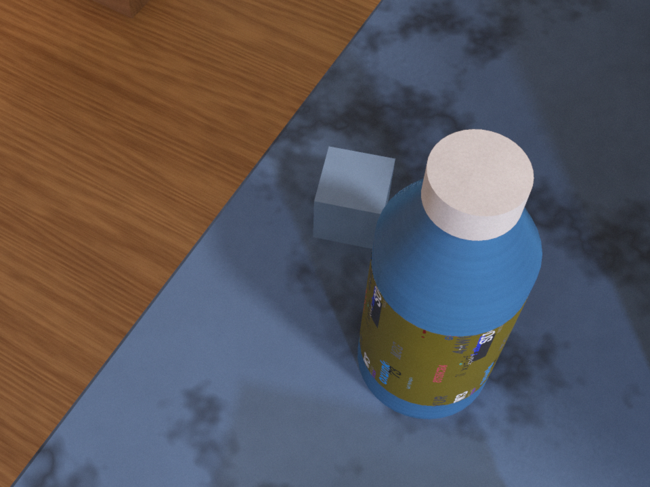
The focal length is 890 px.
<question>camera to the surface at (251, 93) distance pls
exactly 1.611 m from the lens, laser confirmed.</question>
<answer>1.611 m</answer>
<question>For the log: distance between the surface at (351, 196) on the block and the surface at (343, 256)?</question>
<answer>0.037 m</answer>
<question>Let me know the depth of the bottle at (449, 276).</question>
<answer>0.315 m</answer>
